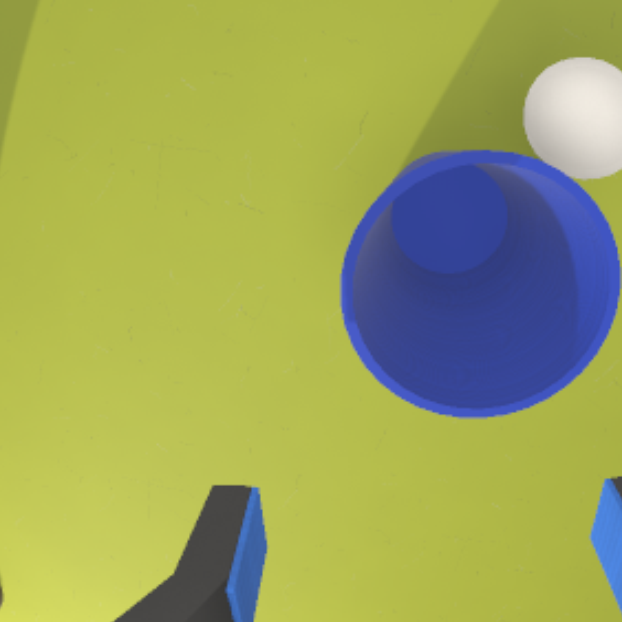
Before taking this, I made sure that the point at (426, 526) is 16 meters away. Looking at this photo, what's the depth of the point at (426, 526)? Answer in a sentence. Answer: That 16 meters doesn't fit this picture. I'd estimate 0.281 meters.
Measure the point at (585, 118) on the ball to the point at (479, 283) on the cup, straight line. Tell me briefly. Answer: Just about 0.074 meters.
